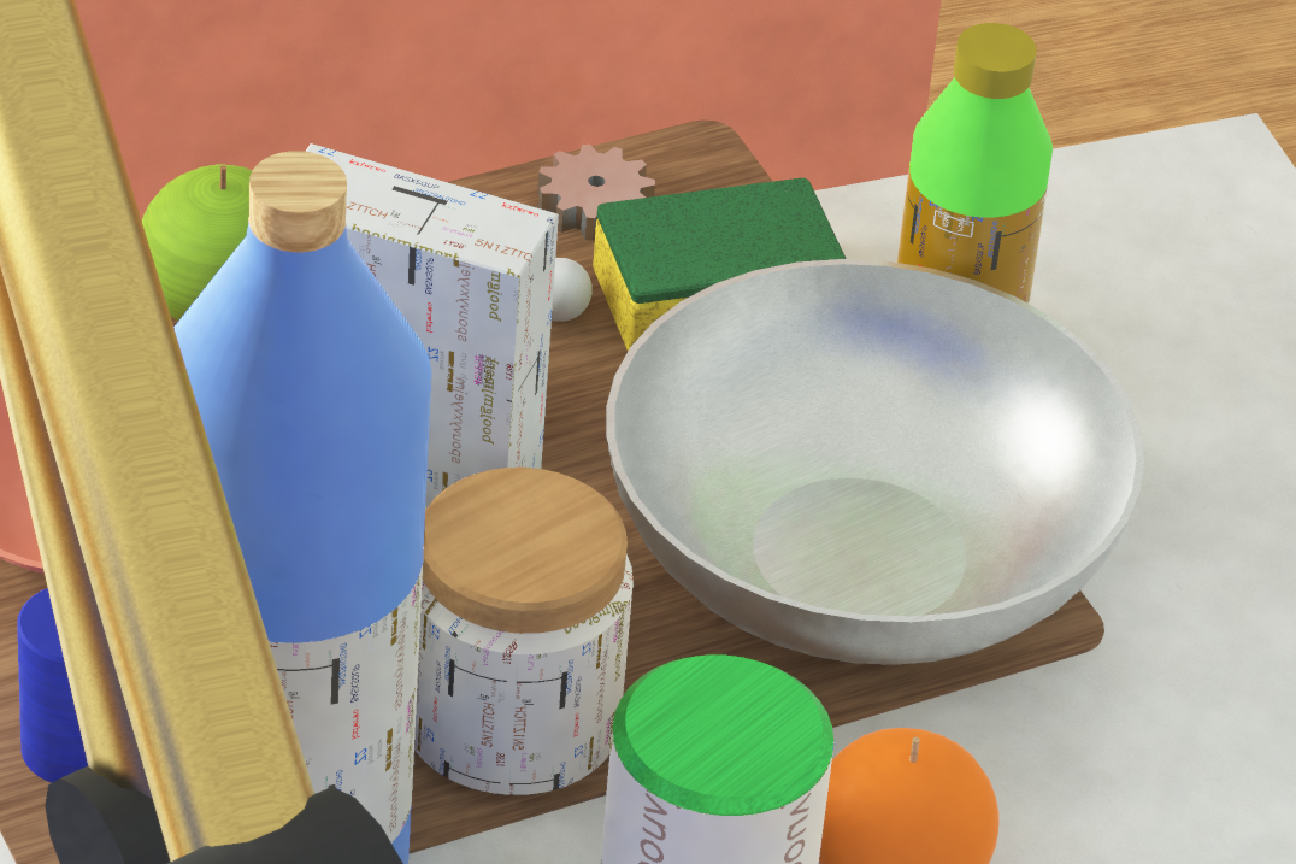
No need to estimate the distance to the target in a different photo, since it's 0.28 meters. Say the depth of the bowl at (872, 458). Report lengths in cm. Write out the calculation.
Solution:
Physical size ≈ 19.6 cm
Opposite edges: (610, 451), (1142, 473)
Size in pixels = √((1142 − 610)² + (473 − 451)²) = 532 px
Focal length ≈ 4870 px
Distance from the camera = focal length × physical size ÷ size in pixels = 4870 × 19.6 ÷ 532 = 179.4 cm
